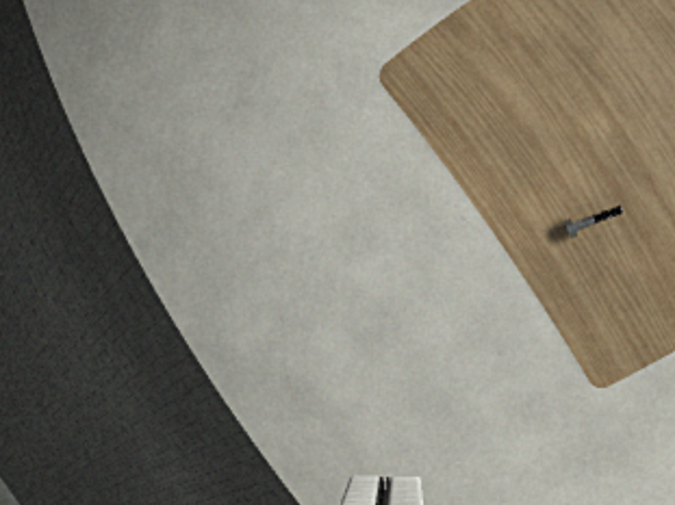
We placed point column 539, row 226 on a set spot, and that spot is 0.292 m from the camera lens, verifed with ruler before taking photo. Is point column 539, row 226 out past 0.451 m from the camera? no
